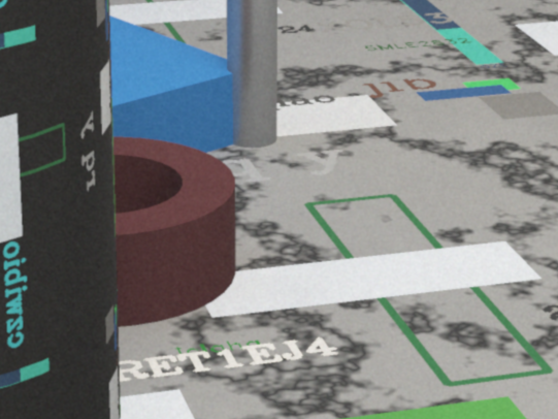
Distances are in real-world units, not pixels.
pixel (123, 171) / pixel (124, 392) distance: 7 centimetres
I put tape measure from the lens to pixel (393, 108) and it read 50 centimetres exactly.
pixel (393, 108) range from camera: 50 centimetres
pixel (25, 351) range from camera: 30 centimetres
